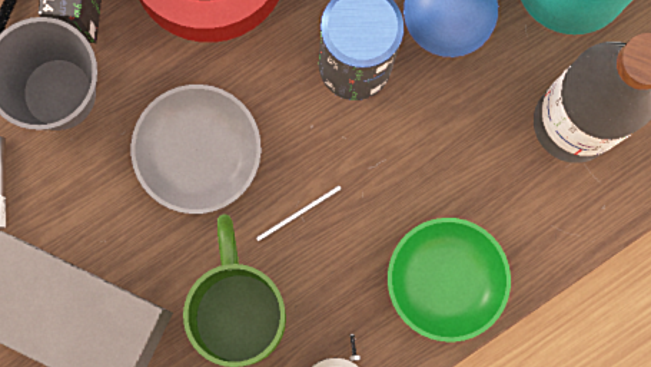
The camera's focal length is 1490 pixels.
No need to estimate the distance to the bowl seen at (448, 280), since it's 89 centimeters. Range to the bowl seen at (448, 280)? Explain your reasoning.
Distance ≈ 89.0 cm (from the question)
There's nothing to calculate: the depth is 89.0 cm.
